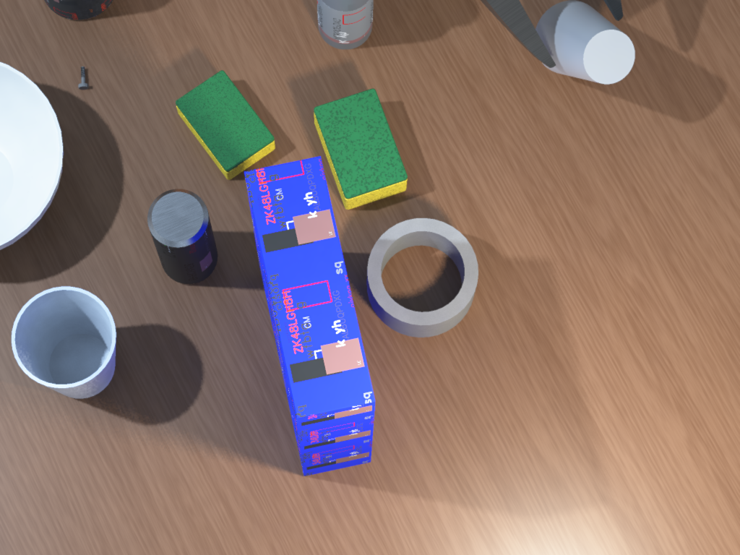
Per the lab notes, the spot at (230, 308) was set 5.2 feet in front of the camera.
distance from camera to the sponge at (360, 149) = 5.2 feet.
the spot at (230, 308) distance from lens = 5.2 feet.
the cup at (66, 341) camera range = 5.2 feet.
